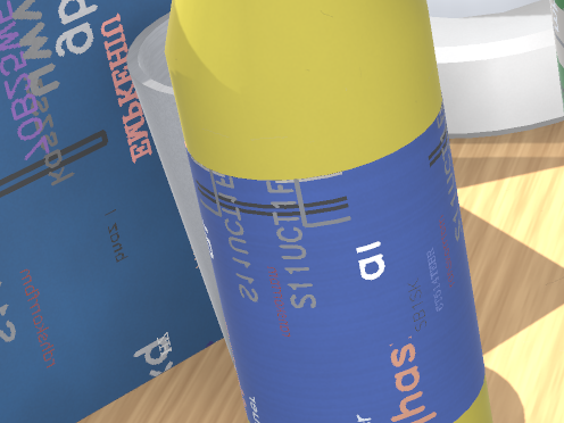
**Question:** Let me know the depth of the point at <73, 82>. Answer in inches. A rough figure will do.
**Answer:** 21 inches

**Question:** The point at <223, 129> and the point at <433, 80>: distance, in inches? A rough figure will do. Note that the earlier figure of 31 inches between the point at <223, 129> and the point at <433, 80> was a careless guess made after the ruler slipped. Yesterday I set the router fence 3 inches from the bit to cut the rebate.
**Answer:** 2 inches

